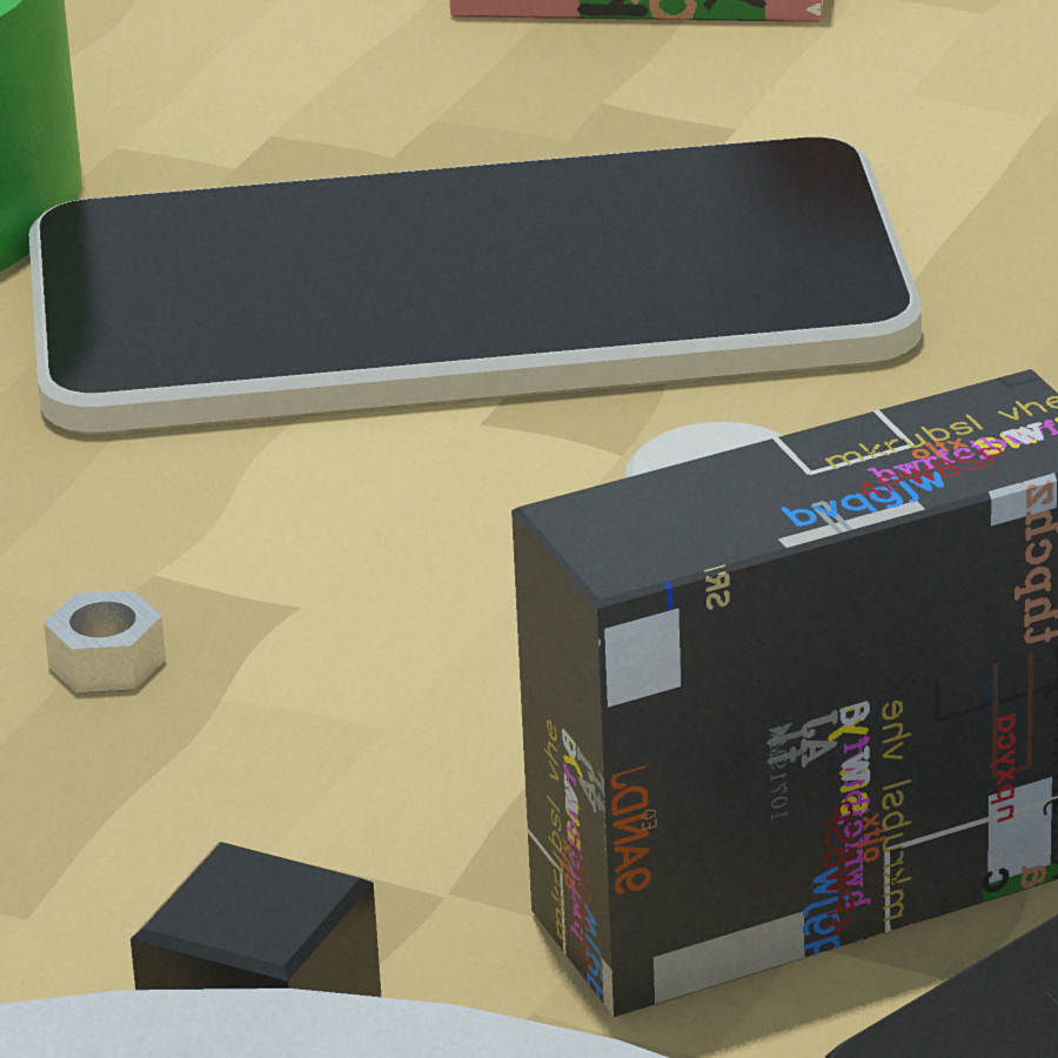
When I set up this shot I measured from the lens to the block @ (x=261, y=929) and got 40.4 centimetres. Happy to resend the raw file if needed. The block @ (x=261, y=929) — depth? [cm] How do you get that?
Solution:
Distance = 40.4 cm, as given
There's nothing to calculate: the depth is 40.4 cm.
